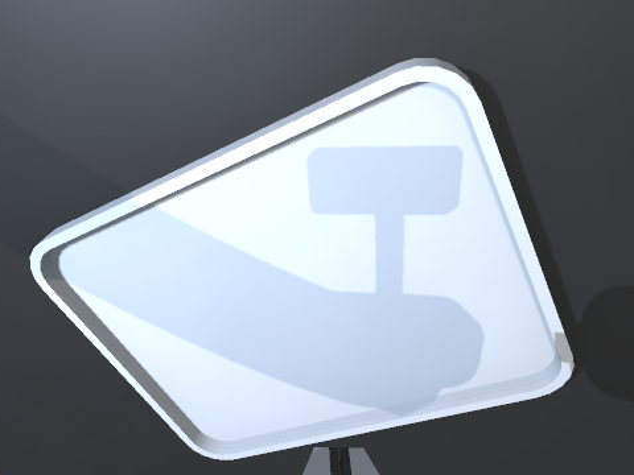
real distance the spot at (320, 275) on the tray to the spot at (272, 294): 37 mm
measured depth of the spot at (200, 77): 259 mm
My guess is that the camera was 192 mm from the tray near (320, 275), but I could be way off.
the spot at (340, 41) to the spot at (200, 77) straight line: 75 mm
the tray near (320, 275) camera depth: 313 mm
